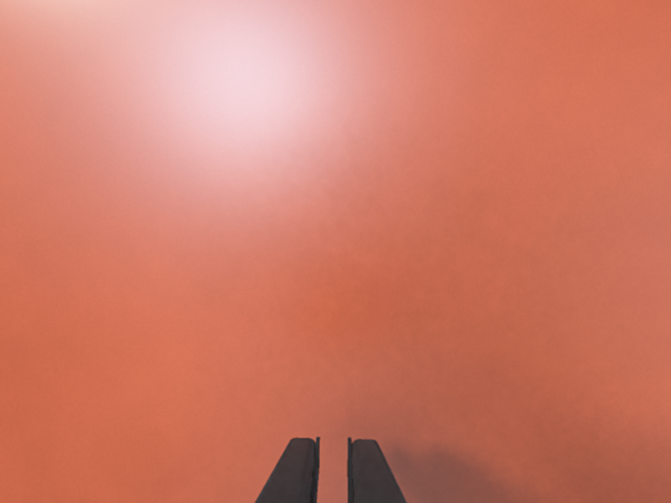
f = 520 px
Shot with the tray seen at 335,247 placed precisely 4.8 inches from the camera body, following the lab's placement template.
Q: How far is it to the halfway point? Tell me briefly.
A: That would be 2.4 inches.
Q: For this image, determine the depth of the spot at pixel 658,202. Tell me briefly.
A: 4.7 inches from the camera.
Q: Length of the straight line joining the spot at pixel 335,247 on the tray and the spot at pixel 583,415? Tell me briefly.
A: It comes to 2.9 inches.
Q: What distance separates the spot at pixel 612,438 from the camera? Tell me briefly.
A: The depth is 5.1 inches.
